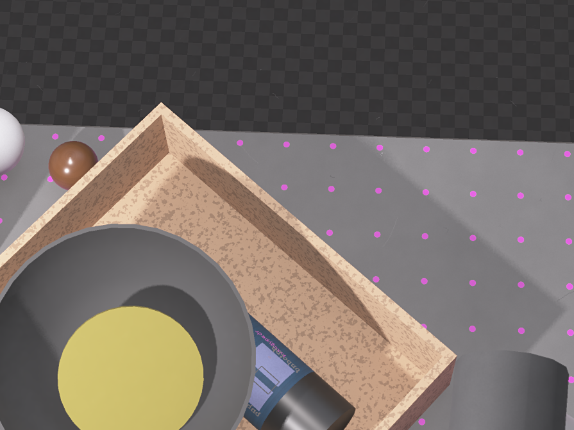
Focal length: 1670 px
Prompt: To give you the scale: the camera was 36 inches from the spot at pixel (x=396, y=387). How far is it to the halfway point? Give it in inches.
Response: 18 inches

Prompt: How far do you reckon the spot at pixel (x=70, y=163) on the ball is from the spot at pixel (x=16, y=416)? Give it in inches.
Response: 6.3 inches

